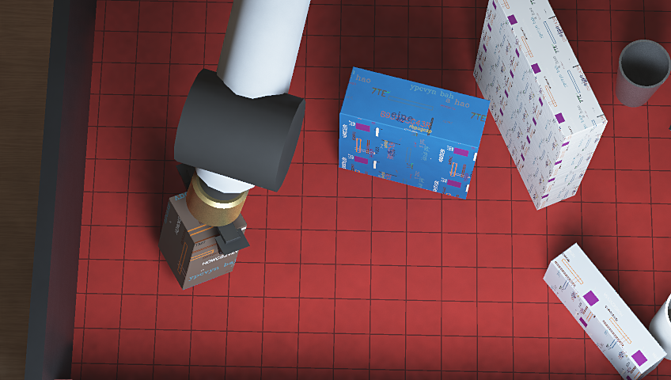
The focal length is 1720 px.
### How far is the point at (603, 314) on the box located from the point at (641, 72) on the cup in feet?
about 1.2 feet

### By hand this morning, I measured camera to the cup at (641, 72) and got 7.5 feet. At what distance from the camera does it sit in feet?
7.5 feet

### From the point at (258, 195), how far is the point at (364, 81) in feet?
about 0.8 feet

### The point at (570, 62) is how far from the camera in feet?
about 6.6 feet

